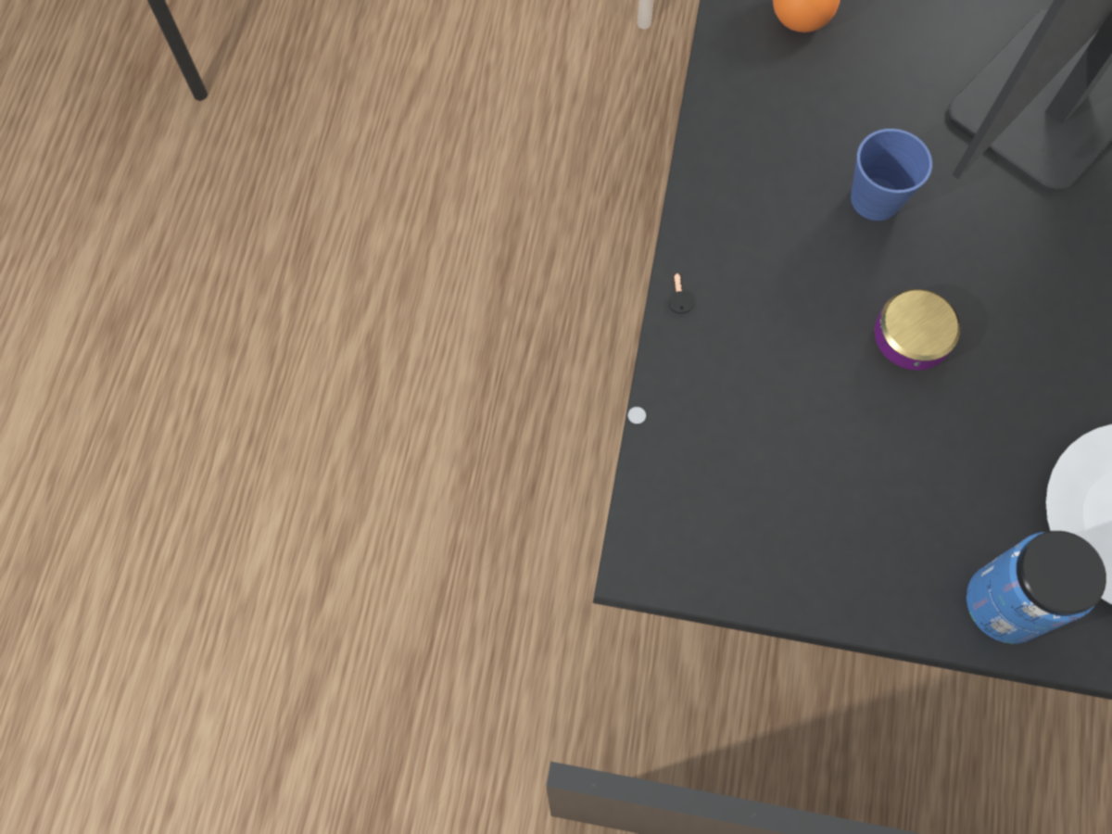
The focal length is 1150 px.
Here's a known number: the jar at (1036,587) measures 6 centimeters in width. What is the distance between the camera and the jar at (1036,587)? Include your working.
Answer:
Actual size = 6.0 cm (your figure)
Edges: (1017, 544), (1054, 628)
Size in the image = √((1054 − 1017)² + (628 − 544)²) = 92 px
Depth = focal length × actual size ÷ size in the image = 1150 × 6.0 ÷ 92 = 75.0 cm
